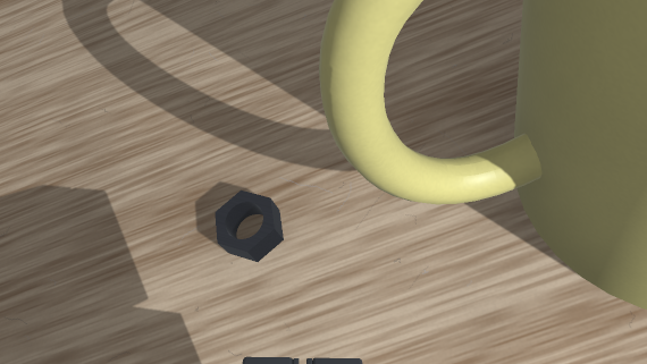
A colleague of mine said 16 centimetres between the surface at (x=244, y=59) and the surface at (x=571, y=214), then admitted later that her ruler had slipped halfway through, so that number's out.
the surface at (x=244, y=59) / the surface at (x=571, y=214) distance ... 12 centimetres
